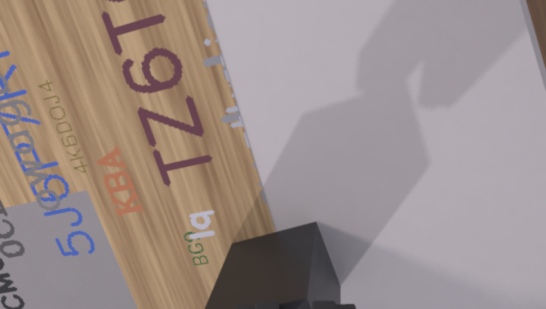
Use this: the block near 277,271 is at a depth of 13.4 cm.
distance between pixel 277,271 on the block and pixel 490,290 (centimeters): 7
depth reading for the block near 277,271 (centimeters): 13.4
